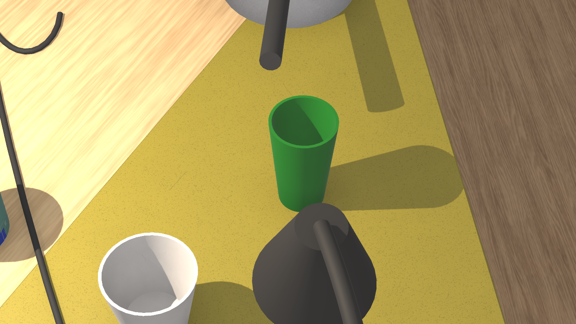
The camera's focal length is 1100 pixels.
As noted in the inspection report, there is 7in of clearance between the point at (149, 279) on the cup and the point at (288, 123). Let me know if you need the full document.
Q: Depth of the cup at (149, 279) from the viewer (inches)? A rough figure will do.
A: 36in
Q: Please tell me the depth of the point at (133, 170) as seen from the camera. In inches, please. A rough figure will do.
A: 39in
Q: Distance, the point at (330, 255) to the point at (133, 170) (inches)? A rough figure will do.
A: 14in
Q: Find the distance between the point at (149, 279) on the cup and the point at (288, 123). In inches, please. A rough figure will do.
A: 7in
